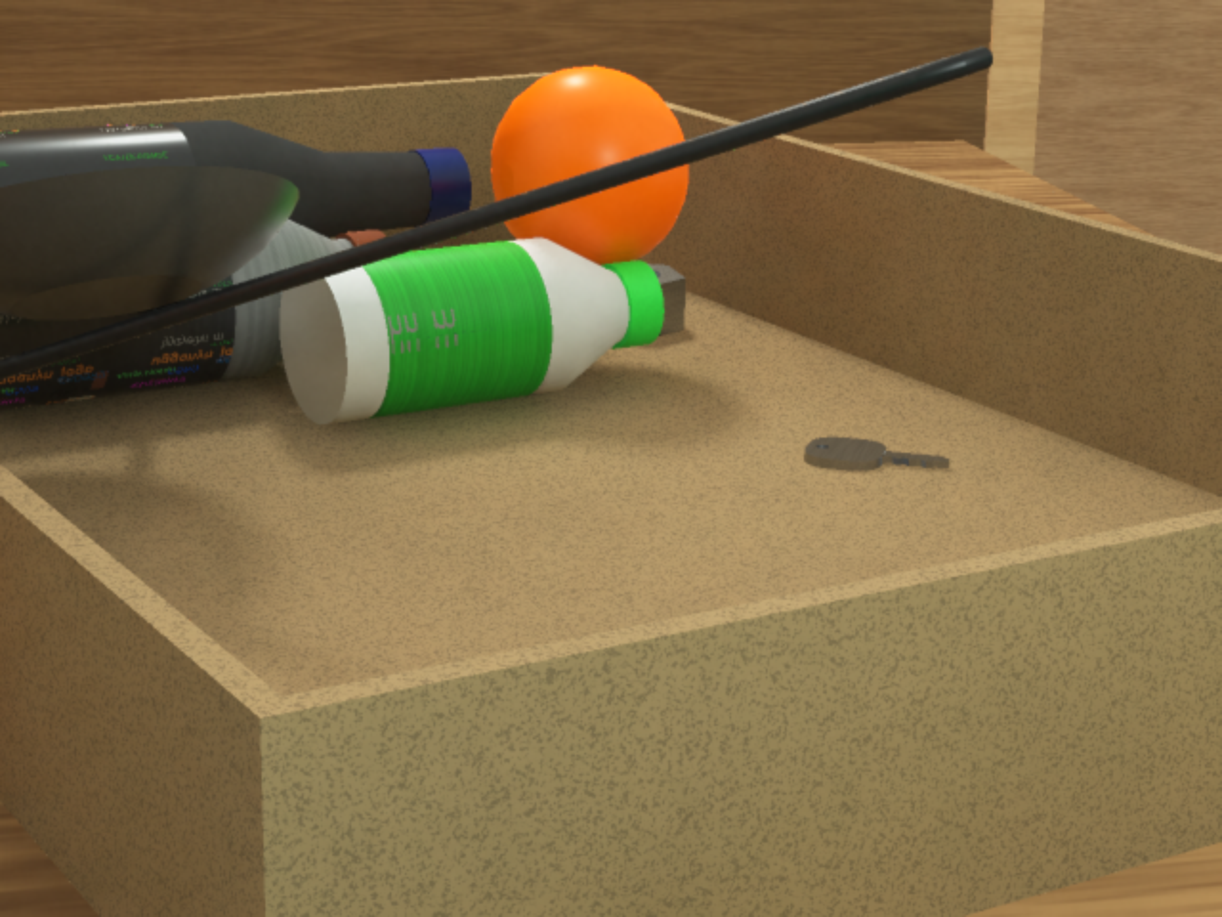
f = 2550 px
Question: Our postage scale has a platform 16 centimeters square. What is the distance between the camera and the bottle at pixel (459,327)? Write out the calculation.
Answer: Real span ≈ 13.3 cm
Edges: (281, 350), (661, 296)
Span in the image = √((661 - 281)² + (350 - 296)²) = 384 px
Depth = focal length × real span / span in the image = 2550 × 13.3 / 384 = 88.3 cm
